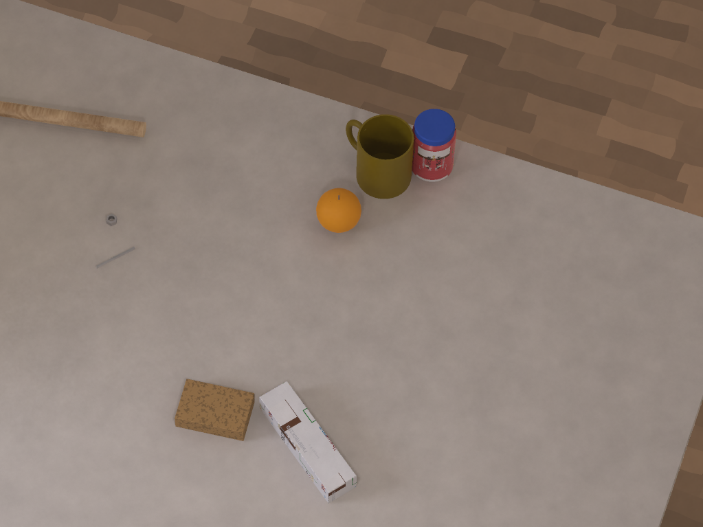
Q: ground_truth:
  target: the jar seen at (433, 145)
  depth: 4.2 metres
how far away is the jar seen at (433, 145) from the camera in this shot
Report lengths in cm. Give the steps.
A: Depth ≈ 420.0 cm (your figure)
There's nothing to calculate: the depth is 420.0 cm.
